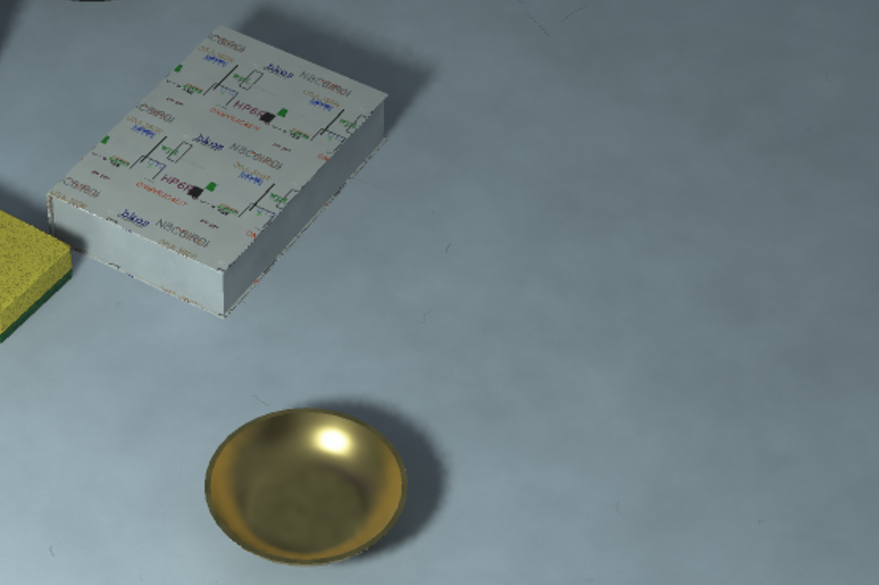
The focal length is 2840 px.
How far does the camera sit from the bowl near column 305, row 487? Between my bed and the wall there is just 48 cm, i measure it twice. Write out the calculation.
Actual span ≈ 10.1 cm
Edges: (205, 487), (406, 487)
Span in pixels = 406 - 205 = 201 px
Depth = focal length · actual span / span in pixels = 2840 · 10.1 / 201 = 142.7 cm
